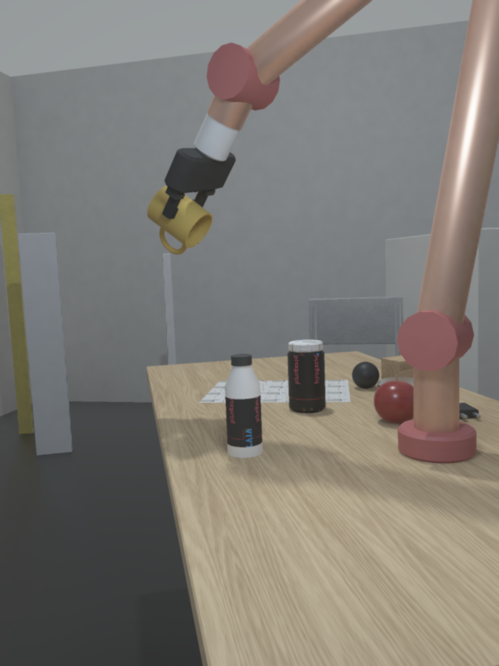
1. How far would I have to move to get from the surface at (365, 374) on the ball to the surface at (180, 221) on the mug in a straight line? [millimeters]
496 mm
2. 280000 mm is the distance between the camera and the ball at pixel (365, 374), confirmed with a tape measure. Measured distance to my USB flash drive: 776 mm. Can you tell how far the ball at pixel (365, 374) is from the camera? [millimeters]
280000 mm can't be right. It looks like about 1190 mm.
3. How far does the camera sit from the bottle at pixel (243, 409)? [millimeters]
803 mm
